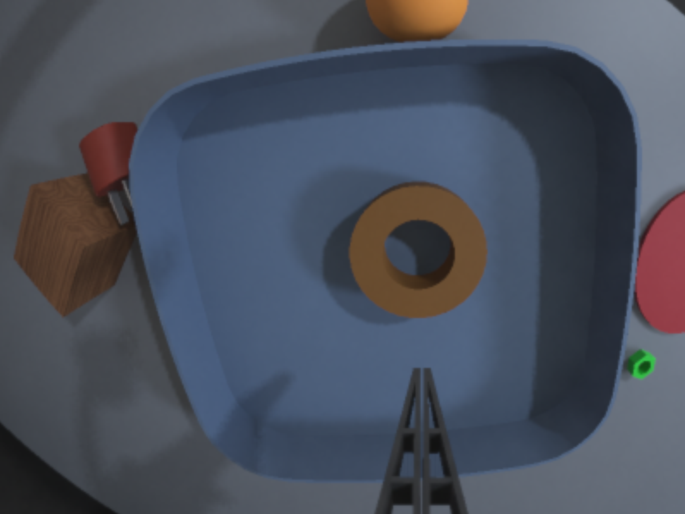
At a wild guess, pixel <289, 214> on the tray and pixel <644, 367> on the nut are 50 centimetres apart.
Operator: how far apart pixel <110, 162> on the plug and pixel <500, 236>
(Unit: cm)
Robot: 20 centimetres.
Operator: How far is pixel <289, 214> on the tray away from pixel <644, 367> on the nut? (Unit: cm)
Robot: 23 centimetres.
